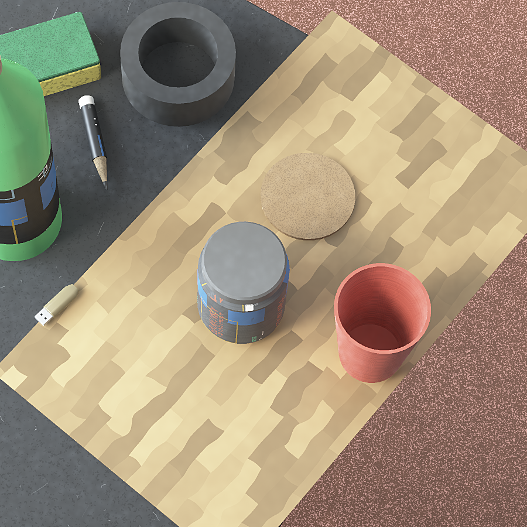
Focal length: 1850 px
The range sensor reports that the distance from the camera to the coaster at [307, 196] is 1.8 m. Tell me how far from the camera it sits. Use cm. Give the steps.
Distance from the camera ≈ 180.0 cm (given)
There's nothing to calculate: the depth is 180.0 cm.
